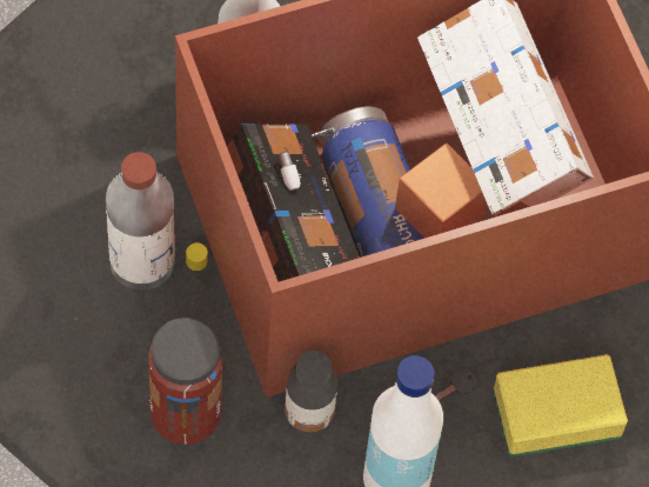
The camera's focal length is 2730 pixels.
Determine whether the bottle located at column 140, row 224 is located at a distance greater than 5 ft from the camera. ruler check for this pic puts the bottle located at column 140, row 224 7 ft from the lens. Yes
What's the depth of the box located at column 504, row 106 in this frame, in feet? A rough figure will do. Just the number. 7
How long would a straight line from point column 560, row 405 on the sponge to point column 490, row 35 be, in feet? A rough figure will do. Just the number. 1
